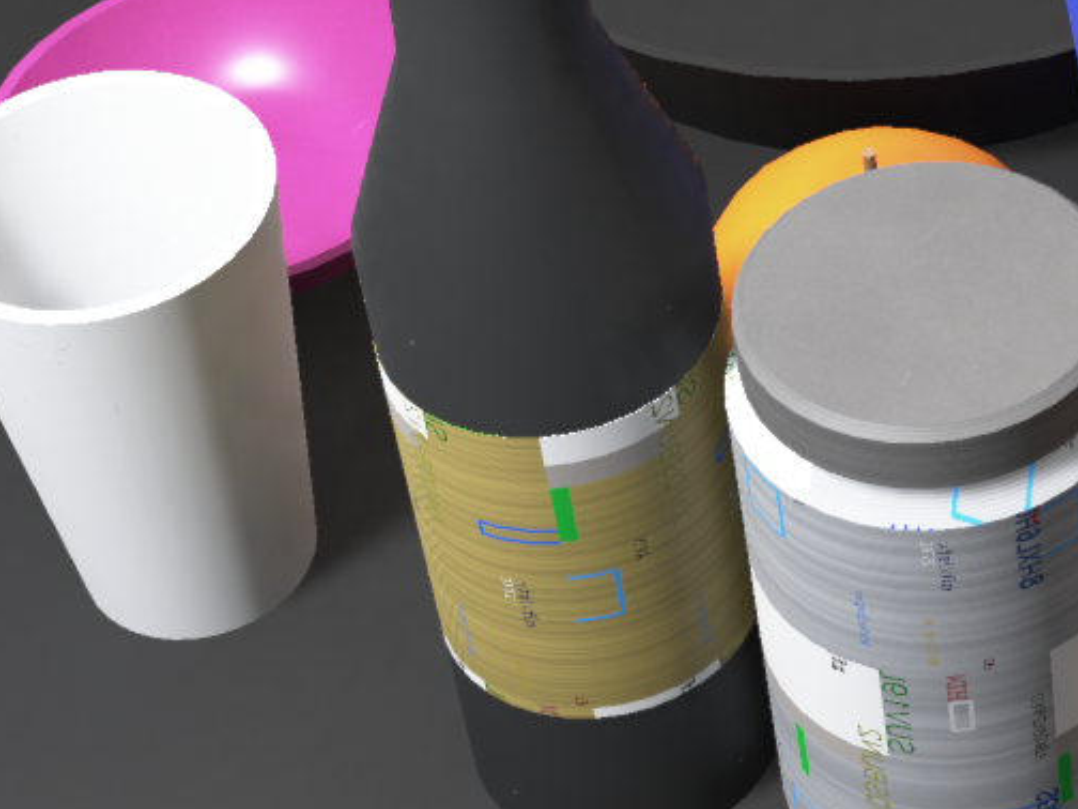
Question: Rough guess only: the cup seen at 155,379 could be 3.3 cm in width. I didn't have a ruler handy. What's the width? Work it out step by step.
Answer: Depth ≈ 72.8 cm
Endpoints: (5, 425), (287, 280)
Apparent size = sqrt((287 - 5)^2 + (425 - 280)^2) = 317 px
Focal length ≈ 3940 px
Real size = depth * apparent size / focal length = 72.8 * 317 / 3940 = 5.9 cm
